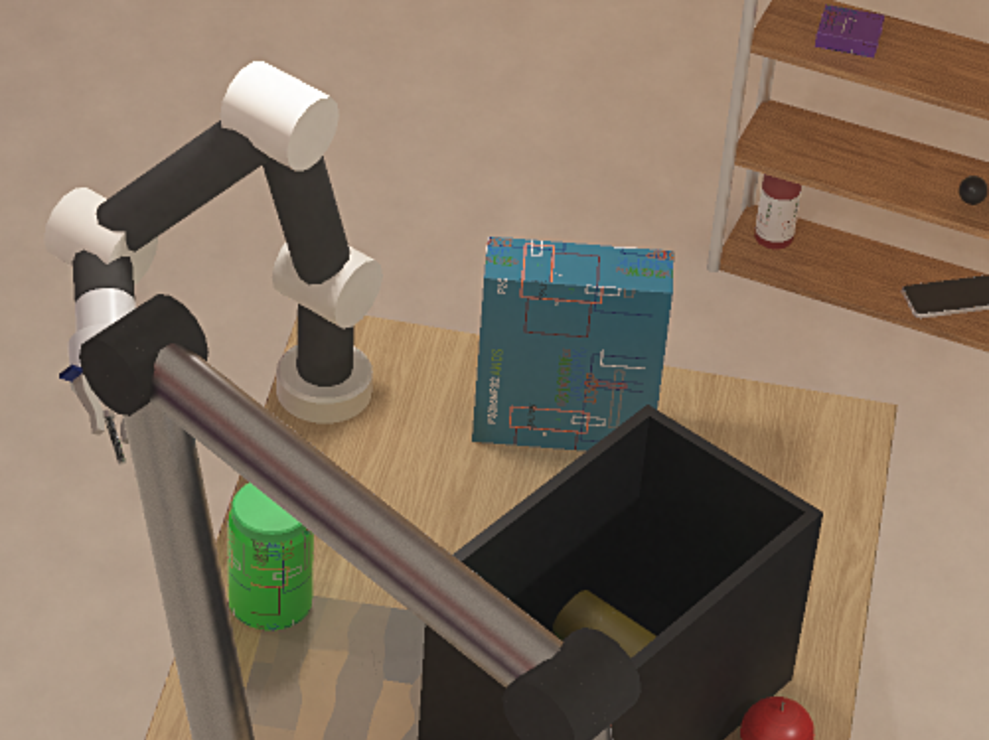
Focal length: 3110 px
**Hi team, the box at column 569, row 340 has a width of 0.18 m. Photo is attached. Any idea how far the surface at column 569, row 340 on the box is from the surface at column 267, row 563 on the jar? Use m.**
0.4

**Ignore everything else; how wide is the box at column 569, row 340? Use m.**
0.18

